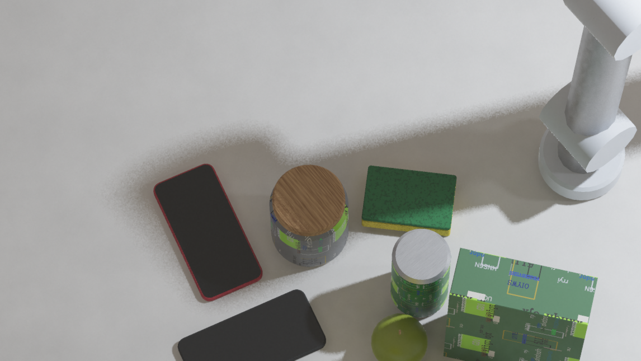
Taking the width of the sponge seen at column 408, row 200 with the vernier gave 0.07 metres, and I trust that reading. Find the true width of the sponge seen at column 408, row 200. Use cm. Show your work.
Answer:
True size = 7.0 cm (your figure)
There's nothing to calculate: the width is 7.0 cm.
